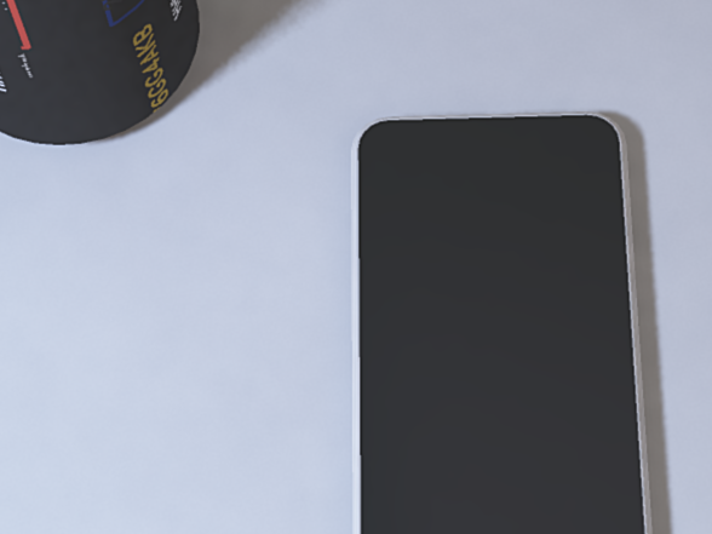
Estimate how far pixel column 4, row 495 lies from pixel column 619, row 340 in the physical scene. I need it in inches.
6.6 in
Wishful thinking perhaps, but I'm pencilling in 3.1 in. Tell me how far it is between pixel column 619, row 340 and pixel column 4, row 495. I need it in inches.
6.6 in
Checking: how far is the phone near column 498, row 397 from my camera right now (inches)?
21.6 in
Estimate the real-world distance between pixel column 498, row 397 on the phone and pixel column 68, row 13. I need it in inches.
5.8 in
